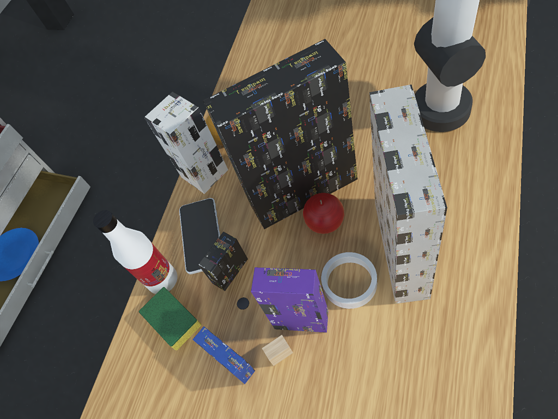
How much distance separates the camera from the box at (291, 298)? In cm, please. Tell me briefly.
About 71.3 centimetres from the camera.

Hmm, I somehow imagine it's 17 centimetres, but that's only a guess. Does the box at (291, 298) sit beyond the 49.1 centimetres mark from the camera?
Yes.

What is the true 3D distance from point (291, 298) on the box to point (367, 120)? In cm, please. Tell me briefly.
approx 48 centimetres

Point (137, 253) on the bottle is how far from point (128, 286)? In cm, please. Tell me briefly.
About 117.2 centimetres, straight-line.

